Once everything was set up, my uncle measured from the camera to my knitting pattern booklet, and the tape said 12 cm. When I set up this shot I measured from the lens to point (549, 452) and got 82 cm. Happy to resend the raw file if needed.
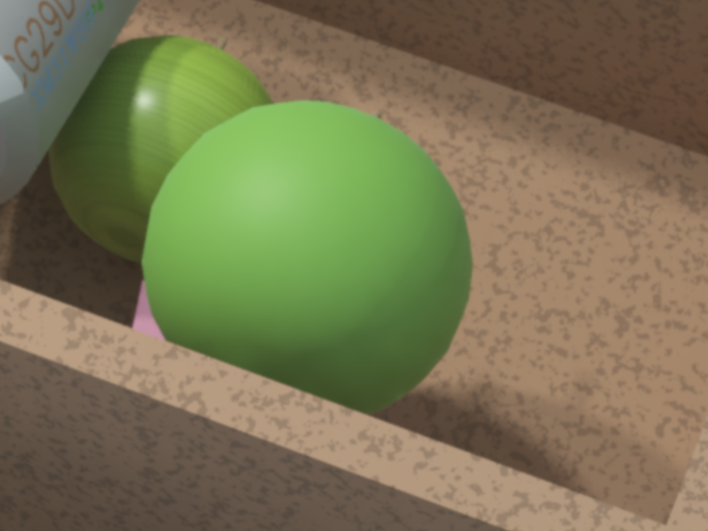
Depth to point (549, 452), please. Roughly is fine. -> 82 cm
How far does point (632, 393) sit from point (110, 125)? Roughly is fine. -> about 15 cm
